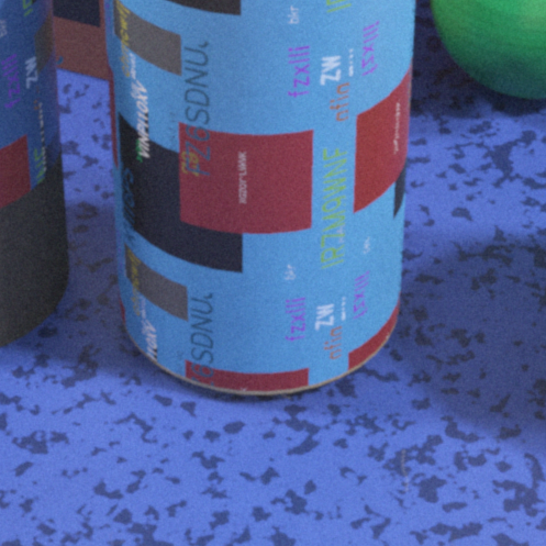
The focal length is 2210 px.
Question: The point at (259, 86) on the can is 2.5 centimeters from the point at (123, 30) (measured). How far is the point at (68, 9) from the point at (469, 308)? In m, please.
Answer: 0.11m.

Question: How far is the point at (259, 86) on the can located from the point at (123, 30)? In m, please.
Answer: 0.025m.

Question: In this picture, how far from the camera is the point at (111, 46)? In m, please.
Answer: 0.361m.

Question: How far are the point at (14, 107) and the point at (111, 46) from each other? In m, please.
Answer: 0.022m.

